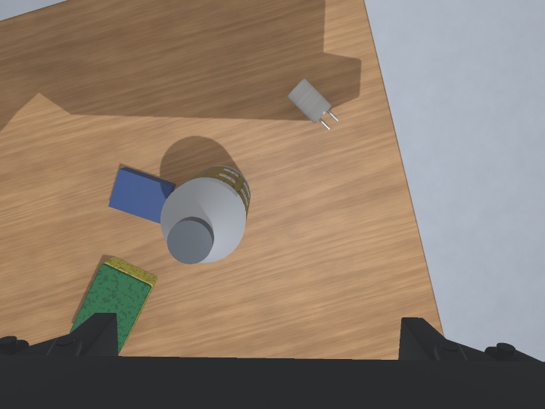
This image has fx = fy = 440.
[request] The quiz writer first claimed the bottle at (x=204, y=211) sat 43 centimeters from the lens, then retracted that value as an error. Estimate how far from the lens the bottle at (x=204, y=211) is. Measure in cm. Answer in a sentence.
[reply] It's 32.3 centimeters away.
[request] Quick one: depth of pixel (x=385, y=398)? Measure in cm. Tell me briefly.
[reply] Around 7.1 centimeters.
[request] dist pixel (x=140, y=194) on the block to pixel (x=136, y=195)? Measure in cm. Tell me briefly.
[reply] Roughly 0.4 centimeters in a straight line.
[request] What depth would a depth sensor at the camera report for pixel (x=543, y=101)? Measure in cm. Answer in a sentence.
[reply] It's roughly 114.5 centimeters from the lens.
